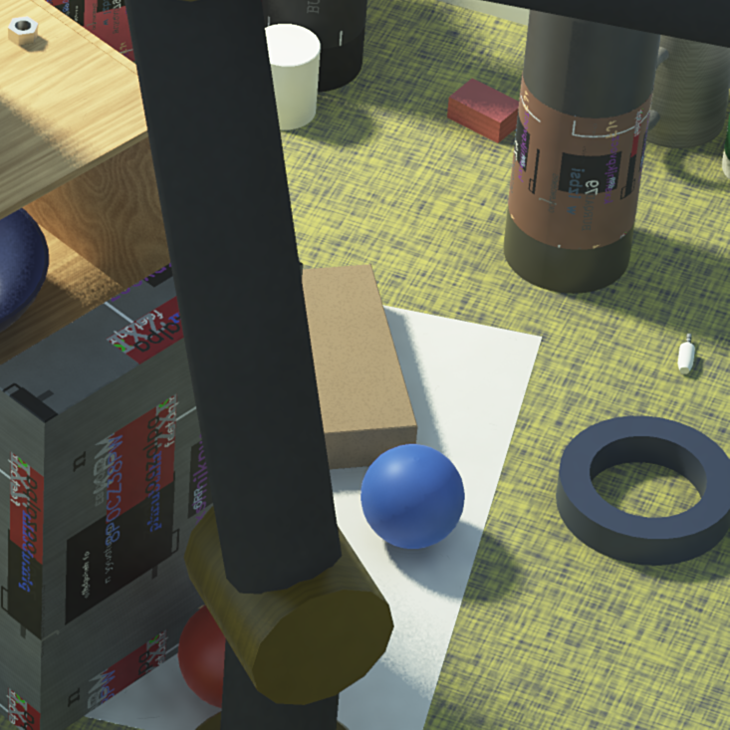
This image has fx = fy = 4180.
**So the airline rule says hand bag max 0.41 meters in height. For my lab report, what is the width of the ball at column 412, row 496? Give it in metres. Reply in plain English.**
I'd say 0.07 meters.

